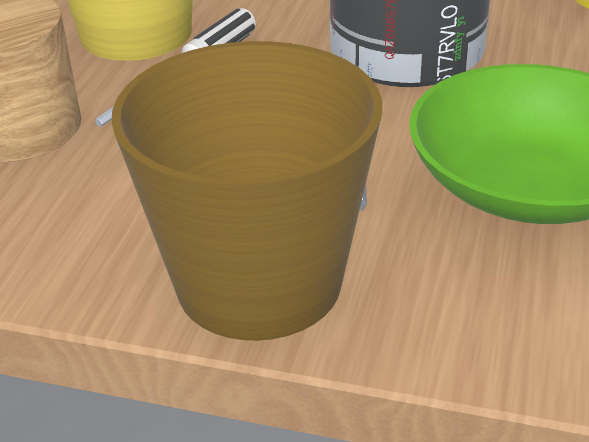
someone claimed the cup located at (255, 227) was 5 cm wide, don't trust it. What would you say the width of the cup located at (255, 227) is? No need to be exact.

8 cm

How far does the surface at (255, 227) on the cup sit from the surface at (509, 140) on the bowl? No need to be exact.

18 cm

